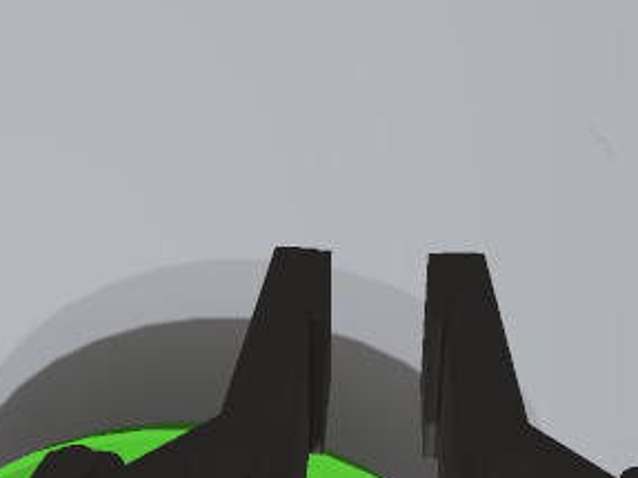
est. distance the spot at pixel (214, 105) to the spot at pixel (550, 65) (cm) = 9
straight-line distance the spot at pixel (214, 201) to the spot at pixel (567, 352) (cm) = 11.8
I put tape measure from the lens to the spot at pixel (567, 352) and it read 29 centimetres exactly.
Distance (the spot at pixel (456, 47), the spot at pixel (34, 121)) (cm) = 11.6
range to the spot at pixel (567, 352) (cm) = 29
